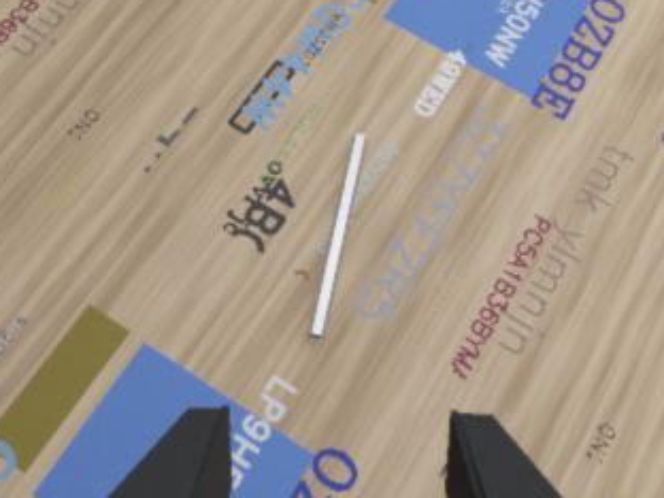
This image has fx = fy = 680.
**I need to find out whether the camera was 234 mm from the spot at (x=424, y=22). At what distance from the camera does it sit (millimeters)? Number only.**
235

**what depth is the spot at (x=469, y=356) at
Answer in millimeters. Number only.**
198

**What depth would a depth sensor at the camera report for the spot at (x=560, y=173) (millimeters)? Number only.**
219

